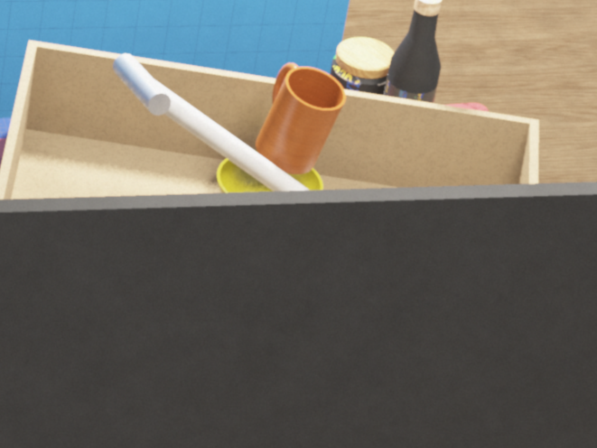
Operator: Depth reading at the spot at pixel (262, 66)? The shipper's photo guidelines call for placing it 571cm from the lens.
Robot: The camera depth at the spot at pixel (262, 66) is 483cm.
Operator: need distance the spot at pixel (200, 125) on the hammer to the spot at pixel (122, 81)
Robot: A string stretched from the spot at pixel (200, 125) on the hammer to the spot at pixel (122, 81) would measure 22cm.
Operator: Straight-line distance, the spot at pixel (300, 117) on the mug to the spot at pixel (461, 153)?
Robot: The direct distance between the spot at pixel (300, 117) on the mug and the spot at pixel (461, 153) works out to 26cm.
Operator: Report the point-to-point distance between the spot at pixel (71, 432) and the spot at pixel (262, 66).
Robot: The Euclidean distance from the spot at pixel (71, 432) to the spot at pixel (262, 66) measures 141cm.
